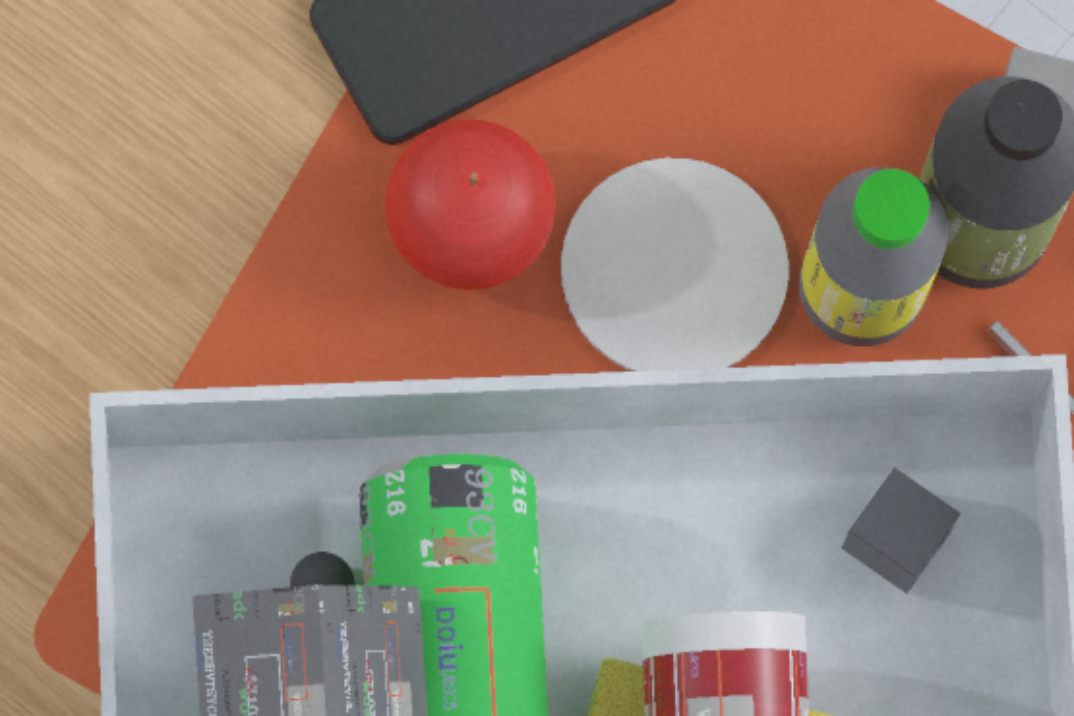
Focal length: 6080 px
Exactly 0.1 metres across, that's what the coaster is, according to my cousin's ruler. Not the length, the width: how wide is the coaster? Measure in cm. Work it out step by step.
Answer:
Real span ≈ 10.0 cm, as given
There's nothing to calculate: the width is 10.0 cm.
